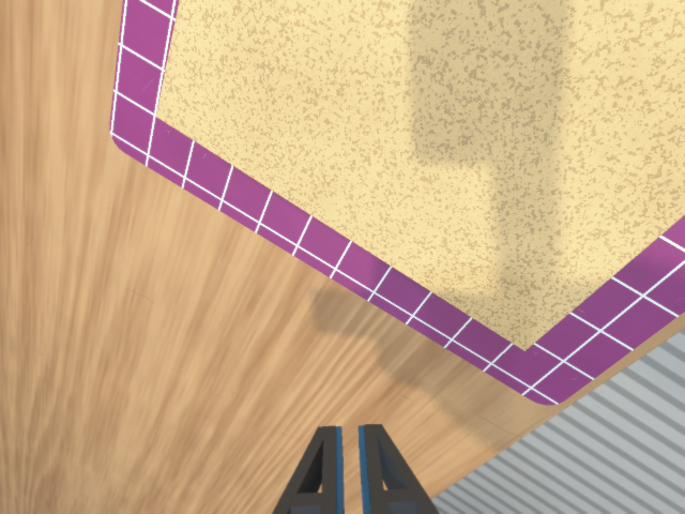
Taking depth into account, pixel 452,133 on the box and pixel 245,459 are 32.3 cm apart.
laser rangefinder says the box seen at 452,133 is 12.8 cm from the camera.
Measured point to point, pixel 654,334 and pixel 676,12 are 14.1 cm apart.
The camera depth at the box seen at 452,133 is 12.8 cm.
